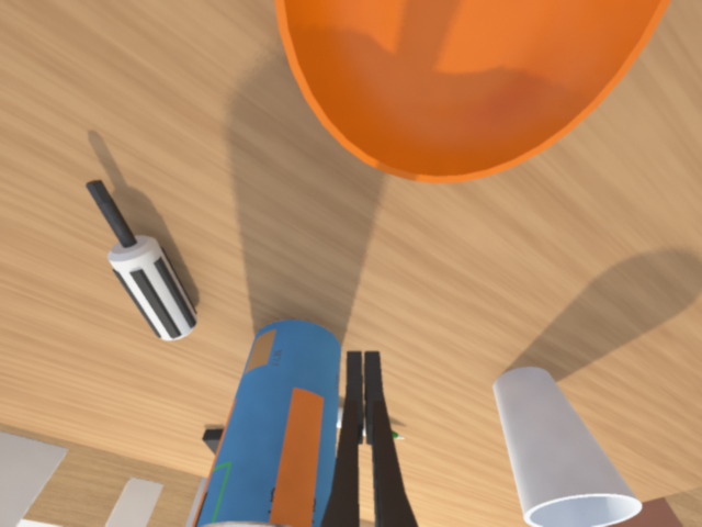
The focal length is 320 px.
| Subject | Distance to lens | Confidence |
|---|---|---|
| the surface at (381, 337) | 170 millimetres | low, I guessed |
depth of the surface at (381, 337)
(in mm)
Approximately 238 millimetres

